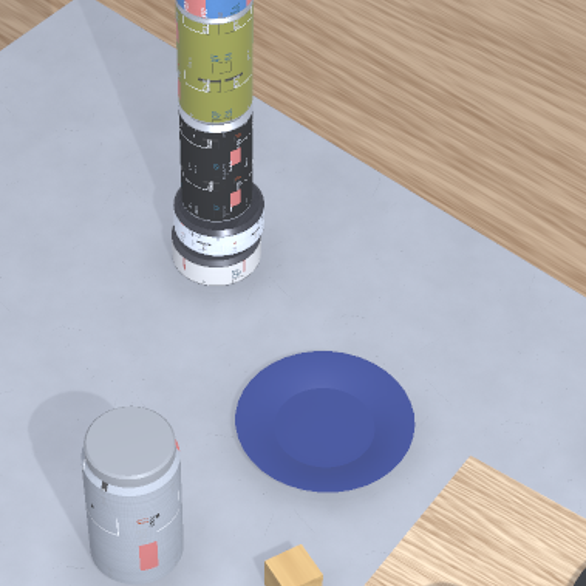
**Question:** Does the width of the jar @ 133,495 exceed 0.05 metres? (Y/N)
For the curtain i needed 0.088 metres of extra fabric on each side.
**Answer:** Y

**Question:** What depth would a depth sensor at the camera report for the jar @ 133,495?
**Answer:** ~1.57 metres

